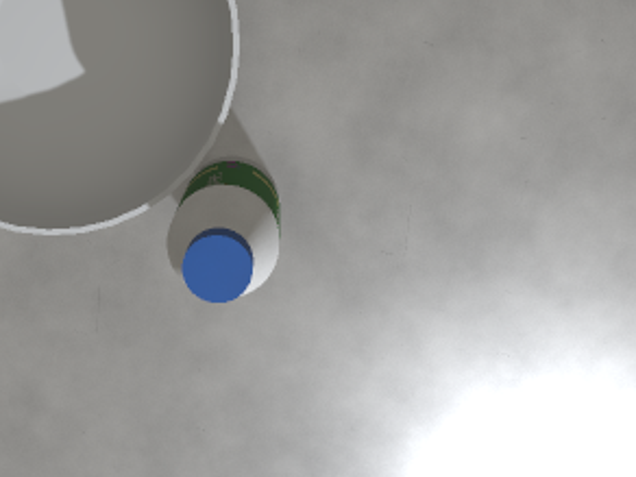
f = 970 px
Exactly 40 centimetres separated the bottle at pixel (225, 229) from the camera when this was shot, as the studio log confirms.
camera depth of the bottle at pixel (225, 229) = 40 centimetres
